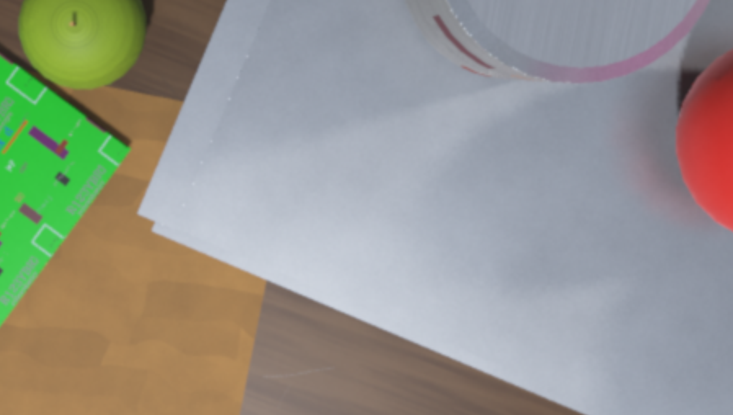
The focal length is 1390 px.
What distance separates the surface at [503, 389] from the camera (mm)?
roughly 903 millimeters
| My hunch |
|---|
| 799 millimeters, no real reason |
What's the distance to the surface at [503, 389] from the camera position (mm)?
roughly 903 millimeters
